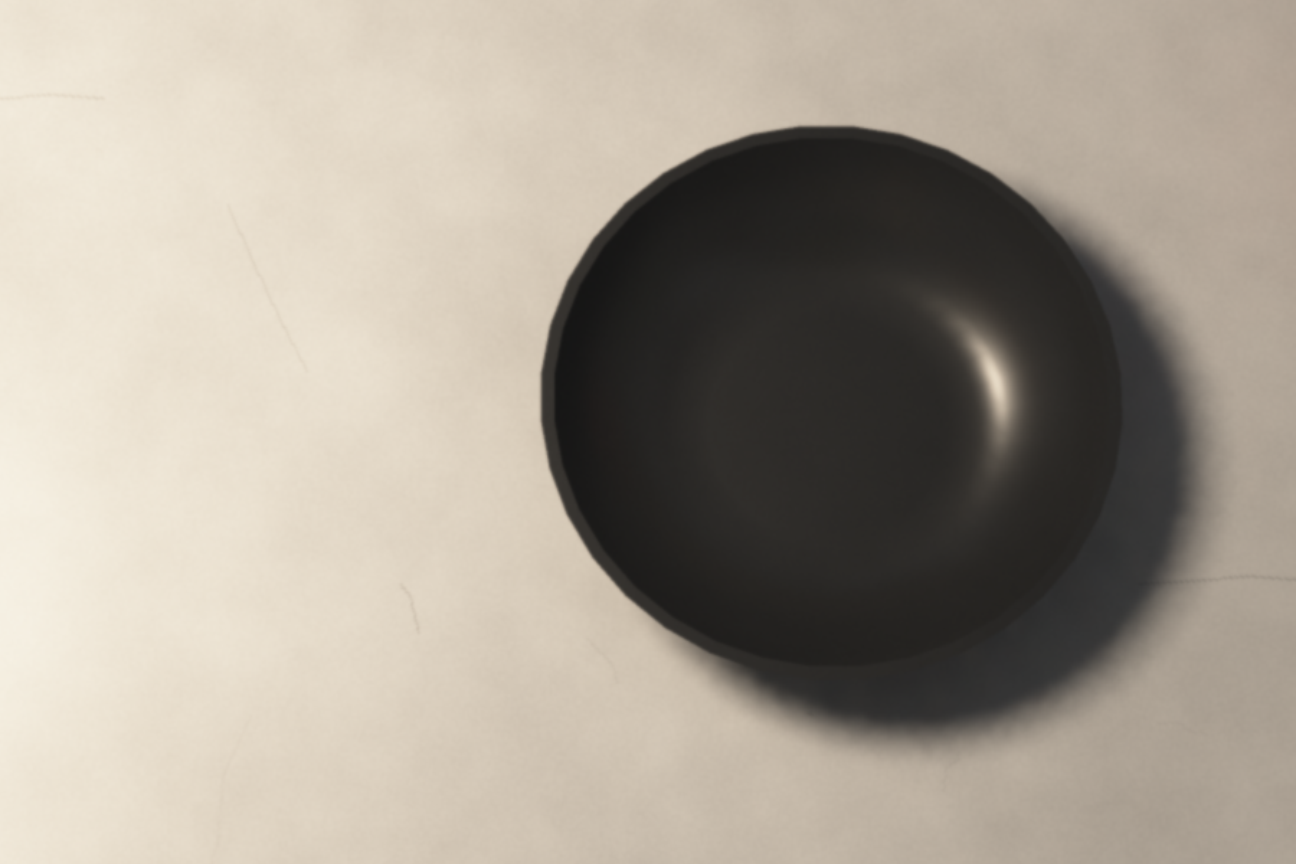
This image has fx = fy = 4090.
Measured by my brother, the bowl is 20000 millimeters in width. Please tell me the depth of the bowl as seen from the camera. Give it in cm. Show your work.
20000 millimeters can't be right, so I'll go by the picture.
True span ≈ 12.9 cm
Endpoints: (542, 402), (1121, 402)
Span in pixels = 1121 − 542 = 579 px
Depth = focal length × true span ÷ span in pixels = 4090 × 12.9 ÷ 579 = 91.1 cm
